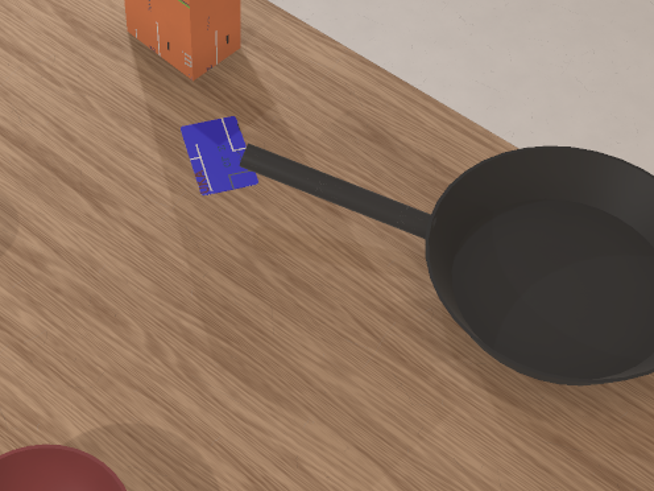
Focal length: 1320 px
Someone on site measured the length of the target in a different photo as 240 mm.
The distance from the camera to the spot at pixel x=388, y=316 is 1117 mm.
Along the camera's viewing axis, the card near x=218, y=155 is 1213 mm out.
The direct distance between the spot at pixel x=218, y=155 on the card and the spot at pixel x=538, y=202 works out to 292 mm.
